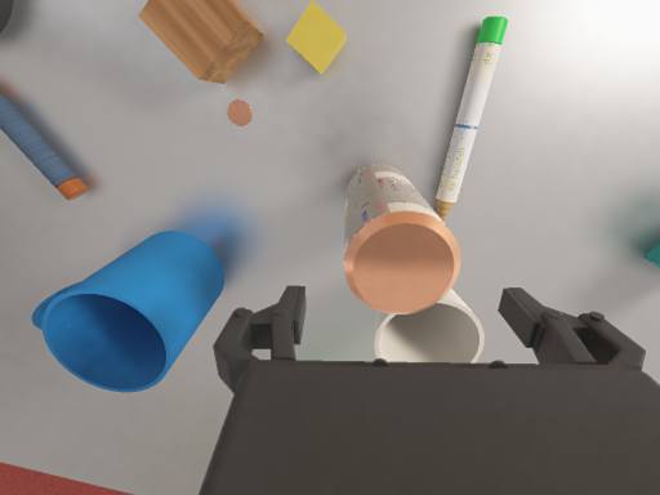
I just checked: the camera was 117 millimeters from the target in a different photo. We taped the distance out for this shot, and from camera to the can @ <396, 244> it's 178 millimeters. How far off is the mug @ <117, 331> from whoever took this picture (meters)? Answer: ~0.337 meters
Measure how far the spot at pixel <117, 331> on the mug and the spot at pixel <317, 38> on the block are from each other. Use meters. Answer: ~0.339 meters
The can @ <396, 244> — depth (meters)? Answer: 0.178 meters
